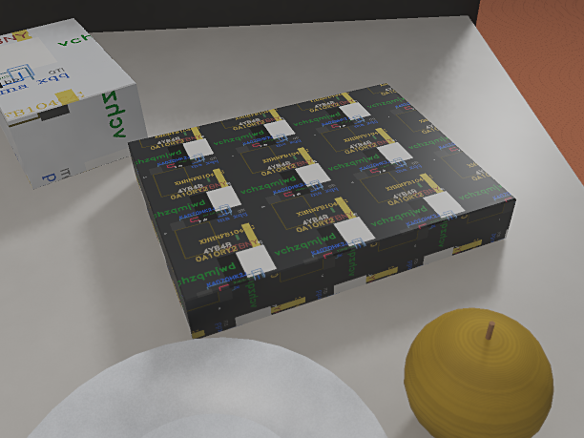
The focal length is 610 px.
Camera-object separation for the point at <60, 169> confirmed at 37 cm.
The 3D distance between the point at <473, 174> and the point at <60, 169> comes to 24 cm.
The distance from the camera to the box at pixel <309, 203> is 31 cm.
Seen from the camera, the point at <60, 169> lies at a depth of 37 cm.
